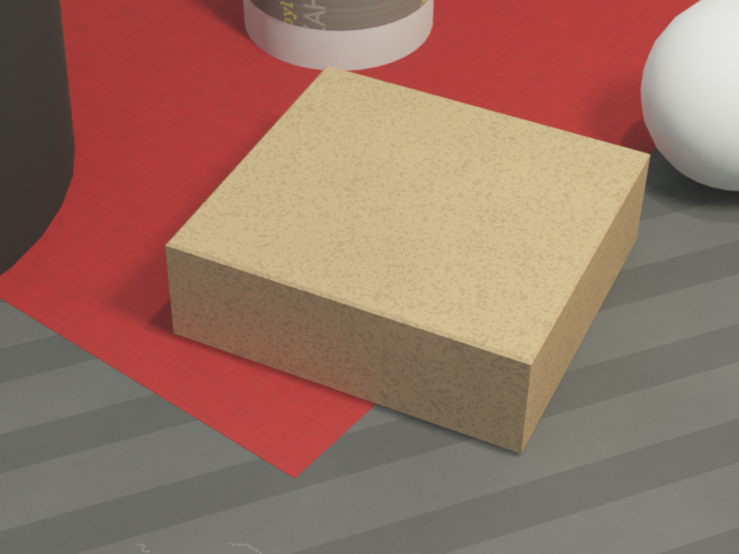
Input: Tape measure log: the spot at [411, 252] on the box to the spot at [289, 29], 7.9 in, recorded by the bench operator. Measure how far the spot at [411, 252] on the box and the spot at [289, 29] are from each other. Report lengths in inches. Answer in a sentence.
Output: Taking depth into account, the spot at [411, 252] on the box and the spot at [289, 29] are 7.9 in apart.
